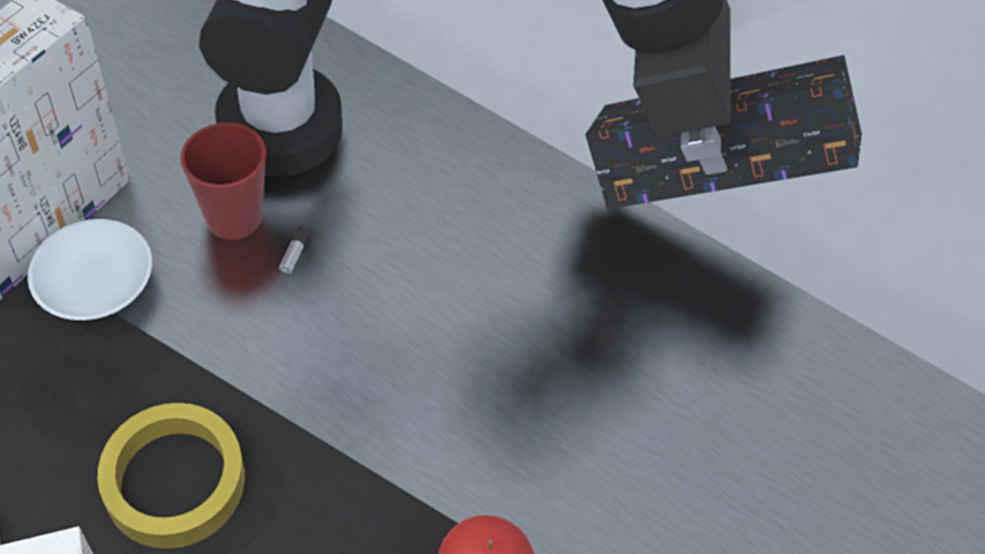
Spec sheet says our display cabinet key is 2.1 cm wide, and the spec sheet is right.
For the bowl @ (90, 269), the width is 9.6 cm.
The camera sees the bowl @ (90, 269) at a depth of 96.5 cm.
